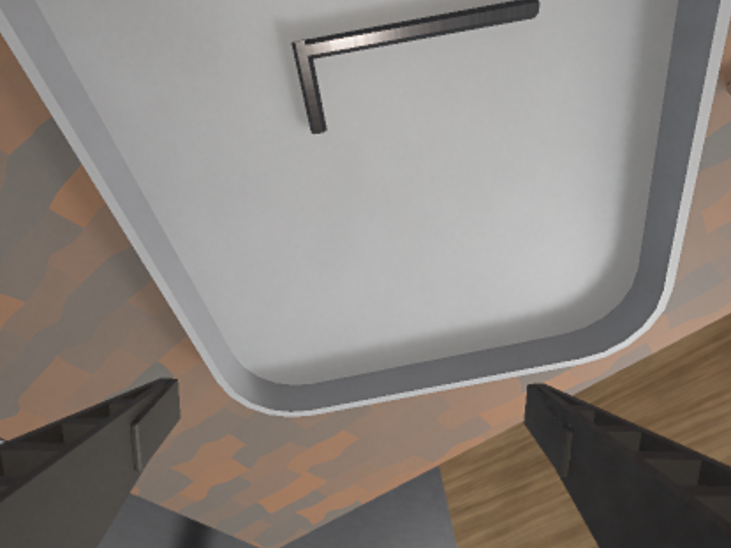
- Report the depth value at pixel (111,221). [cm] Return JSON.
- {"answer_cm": 15.5}
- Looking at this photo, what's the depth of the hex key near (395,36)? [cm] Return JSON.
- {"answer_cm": 11.8}
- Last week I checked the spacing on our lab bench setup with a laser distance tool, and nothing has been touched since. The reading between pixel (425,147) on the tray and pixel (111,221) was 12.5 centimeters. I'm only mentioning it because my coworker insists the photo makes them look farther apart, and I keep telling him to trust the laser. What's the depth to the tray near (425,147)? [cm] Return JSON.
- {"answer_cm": 14.3}
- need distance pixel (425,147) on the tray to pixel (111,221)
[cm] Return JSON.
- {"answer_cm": 12.5}
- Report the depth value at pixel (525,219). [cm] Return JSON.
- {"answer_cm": 16.2}
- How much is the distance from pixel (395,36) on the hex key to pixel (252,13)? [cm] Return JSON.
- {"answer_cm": 4.4}
